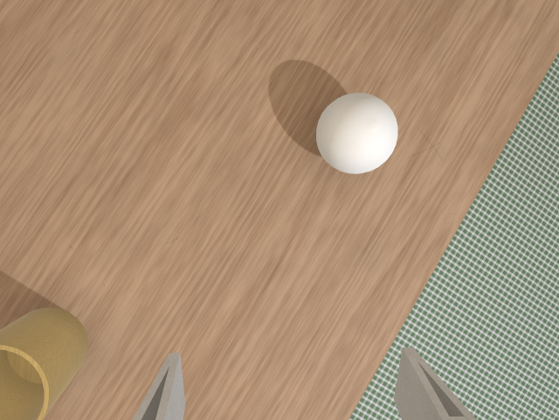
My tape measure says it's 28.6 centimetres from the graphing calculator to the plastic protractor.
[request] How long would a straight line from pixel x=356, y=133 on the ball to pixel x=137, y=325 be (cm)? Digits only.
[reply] 25.9
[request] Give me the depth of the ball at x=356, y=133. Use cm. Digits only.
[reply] 33.6
